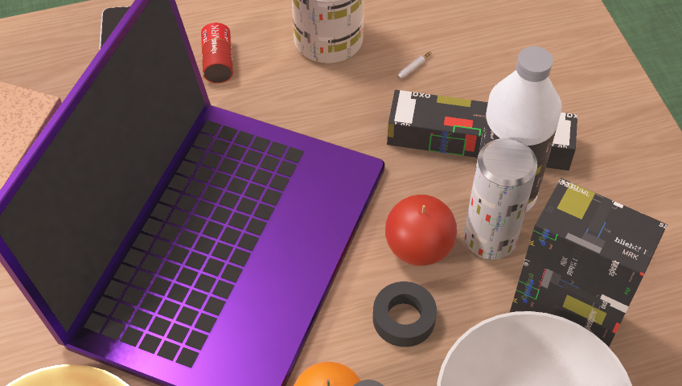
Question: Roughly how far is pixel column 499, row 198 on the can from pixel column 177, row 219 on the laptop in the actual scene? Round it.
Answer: 32cm

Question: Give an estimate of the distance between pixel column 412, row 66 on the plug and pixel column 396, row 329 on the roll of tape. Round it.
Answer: 33cm

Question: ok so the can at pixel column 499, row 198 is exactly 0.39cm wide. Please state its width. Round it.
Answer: It looks closer to 5cm, so I'd double-check that 0.39cm.

